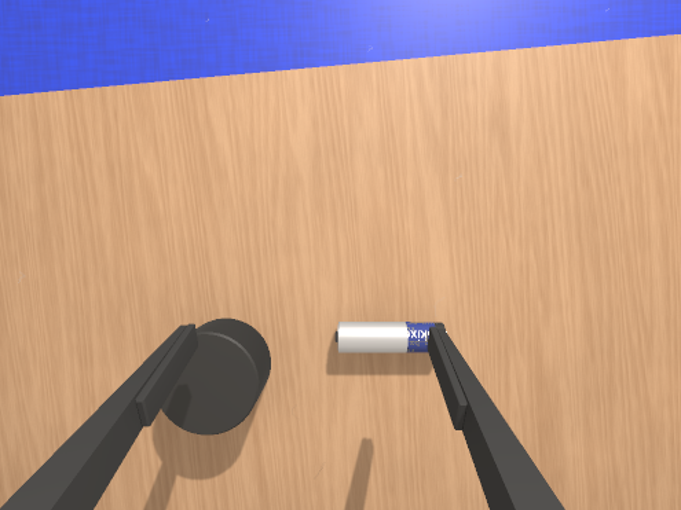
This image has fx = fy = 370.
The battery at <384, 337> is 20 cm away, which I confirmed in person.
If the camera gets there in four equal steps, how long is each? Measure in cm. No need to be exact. 5 cm
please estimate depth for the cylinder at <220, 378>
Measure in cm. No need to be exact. 19 cm
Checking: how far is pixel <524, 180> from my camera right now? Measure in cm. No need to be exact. 21 cm
